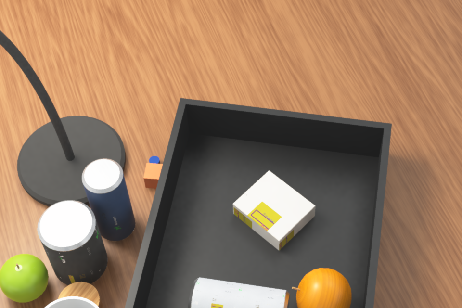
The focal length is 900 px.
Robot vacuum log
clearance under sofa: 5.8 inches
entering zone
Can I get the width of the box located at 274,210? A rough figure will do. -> 4 inches
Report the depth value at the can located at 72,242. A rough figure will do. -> 44 inches
